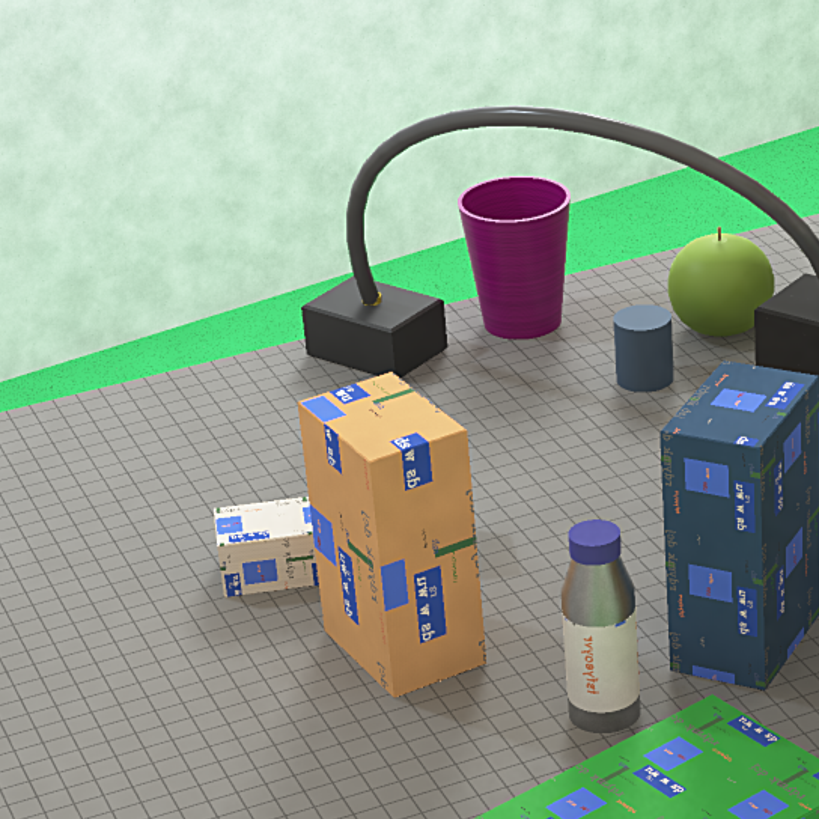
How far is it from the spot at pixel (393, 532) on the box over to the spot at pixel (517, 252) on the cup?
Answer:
Around 0.47 m
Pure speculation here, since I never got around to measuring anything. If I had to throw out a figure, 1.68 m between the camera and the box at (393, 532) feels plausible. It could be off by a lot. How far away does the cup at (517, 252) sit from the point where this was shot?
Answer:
Around 2.04 m
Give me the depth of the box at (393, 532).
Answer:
Around 1.62 m
